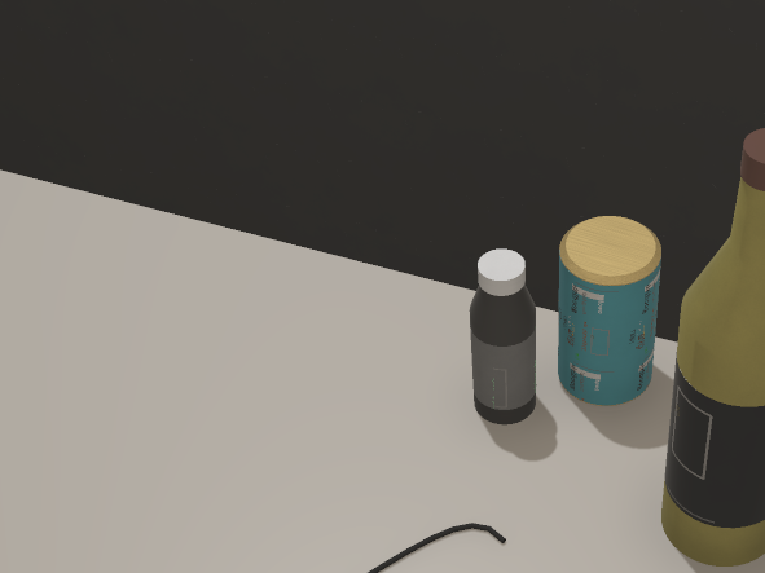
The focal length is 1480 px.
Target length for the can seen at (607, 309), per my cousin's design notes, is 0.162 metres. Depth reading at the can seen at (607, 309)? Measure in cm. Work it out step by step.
Physical span ≈ 13.1 cm
Edges: (607, 405), (611, 216)
Span in pixels = √((611 - 607)² + (405 - 216)²) = 189 px
Depth = focal length × physical span / span in pixels = 1480 × 13.1 / 189 = 102.6 cm
